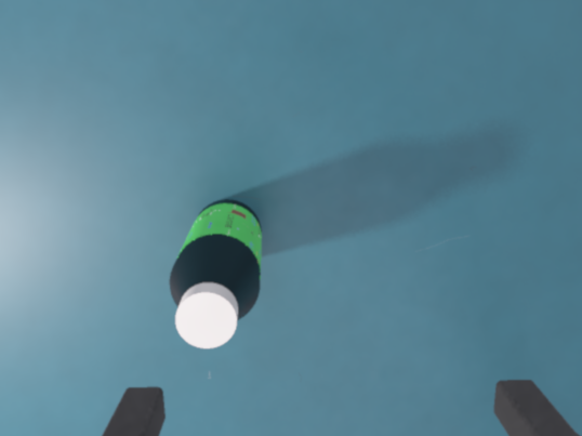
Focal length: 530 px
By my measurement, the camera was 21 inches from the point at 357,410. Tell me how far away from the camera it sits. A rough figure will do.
21 inches

